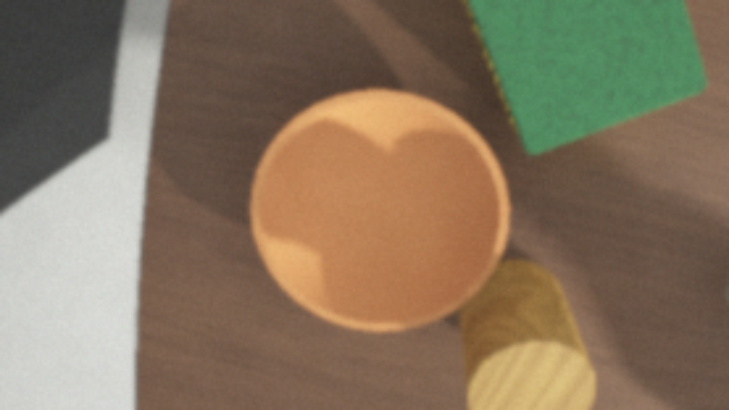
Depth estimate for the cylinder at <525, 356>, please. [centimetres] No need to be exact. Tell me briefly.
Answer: That's 21 cm.
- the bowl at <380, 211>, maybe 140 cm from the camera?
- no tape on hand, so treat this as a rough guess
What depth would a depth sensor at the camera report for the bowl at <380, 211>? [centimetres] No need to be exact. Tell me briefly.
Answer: Close to 26 cm.
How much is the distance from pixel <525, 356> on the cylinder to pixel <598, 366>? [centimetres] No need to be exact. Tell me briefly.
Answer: That's roughly 9 cm.
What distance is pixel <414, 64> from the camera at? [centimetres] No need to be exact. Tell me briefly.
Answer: I'd say 24 cm.
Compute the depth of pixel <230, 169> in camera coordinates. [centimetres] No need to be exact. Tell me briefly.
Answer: 26 cm or so.
